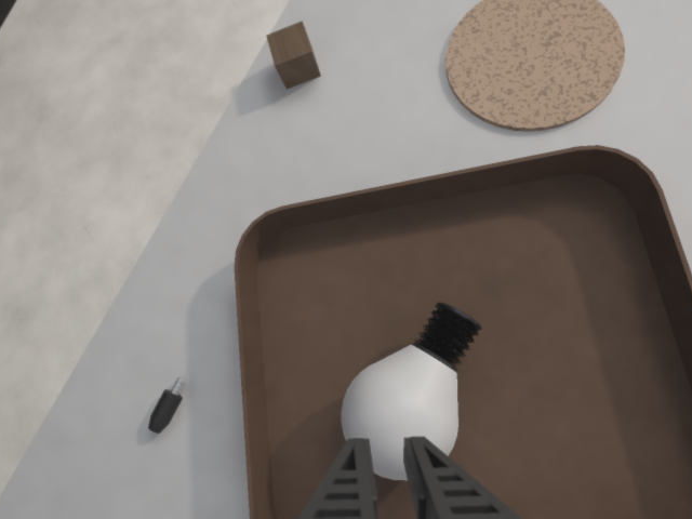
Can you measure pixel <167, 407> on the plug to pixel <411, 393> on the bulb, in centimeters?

15

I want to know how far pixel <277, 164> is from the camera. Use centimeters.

32

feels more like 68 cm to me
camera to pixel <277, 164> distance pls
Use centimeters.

32

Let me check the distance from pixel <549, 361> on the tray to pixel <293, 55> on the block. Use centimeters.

24

